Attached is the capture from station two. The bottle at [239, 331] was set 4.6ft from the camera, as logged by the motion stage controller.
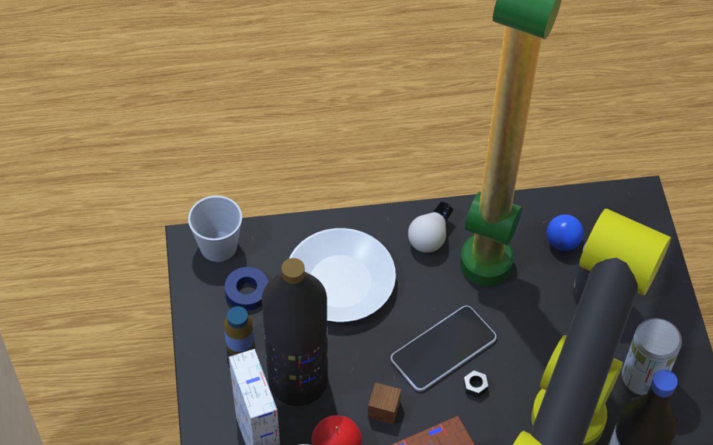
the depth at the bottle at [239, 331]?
4.6ft
